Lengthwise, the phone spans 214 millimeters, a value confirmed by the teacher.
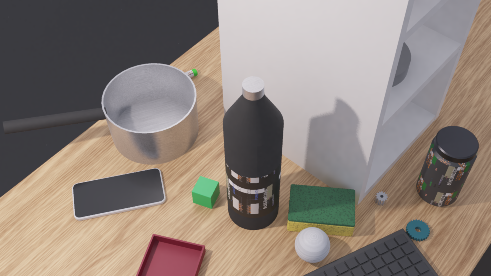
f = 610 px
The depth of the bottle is 1176 millimeters.
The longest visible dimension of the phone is 214 millimeters.
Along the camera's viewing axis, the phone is 1447 millimeters out.
